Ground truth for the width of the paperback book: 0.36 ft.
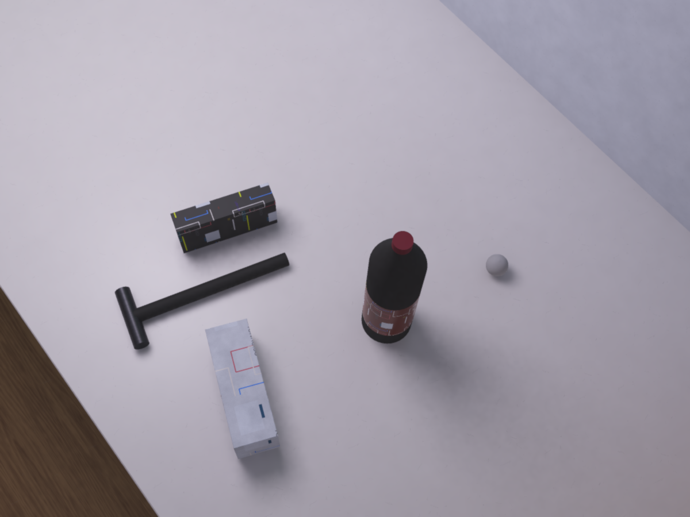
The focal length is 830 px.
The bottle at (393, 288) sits 4 ft from the camera.
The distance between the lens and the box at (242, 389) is 4.3 ft.
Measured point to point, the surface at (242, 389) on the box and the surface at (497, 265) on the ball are 1.6 ft apart.
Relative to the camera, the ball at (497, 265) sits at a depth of 4.8 ft.
